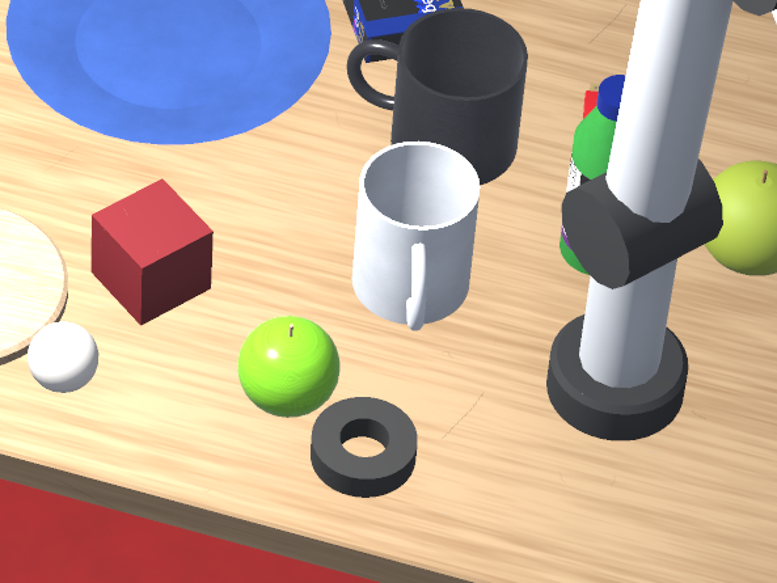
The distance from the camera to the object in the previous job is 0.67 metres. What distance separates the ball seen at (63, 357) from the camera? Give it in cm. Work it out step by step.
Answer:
Actual span ≈ 4.5 cm
Edges: (28, 357), (97, 357)
Span in the image = 97 - 28 = 69 px
Focal length ≈ 4110 px
Depth = focal length · actual span / span in the image = 4110 · 4.5 / 69 = 268.0 cm
